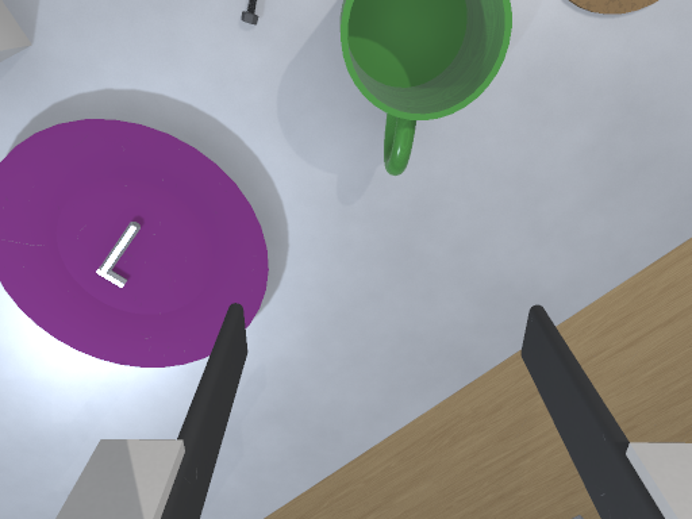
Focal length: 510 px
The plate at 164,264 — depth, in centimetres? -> 34.7 cm.
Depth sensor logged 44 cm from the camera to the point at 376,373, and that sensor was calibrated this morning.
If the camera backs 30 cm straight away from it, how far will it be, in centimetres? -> 74 cm.
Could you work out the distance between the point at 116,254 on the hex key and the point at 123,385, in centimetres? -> 13.8 cm.
